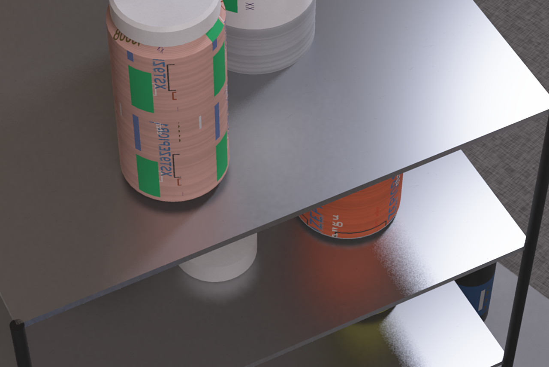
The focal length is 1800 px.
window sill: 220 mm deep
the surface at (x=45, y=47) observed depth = 1123 mm
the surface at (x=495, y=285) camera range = 1531 mm
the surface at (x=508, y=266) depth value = 2291 mm
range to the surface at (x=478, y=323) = 1333 mm
